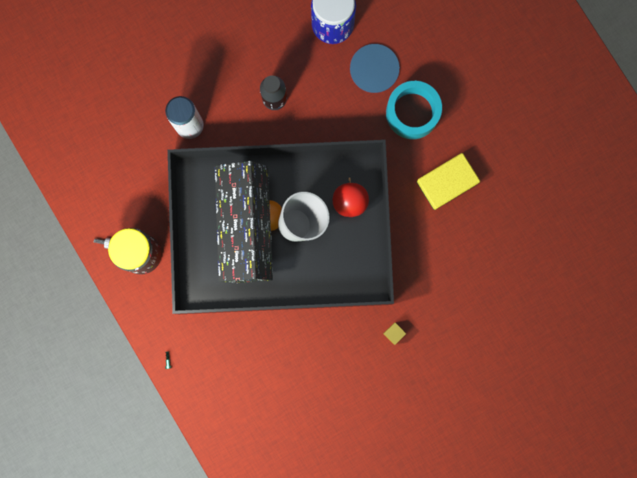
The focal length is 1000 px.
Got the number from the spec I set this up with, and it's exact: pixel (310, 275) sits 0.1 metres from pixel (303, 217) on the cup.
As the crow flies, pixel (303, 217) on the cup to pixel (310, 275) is 0.1 metres.
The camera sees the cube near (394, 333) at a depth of 1.6 metres.
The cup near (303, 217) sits 1.6 metres from the camera.
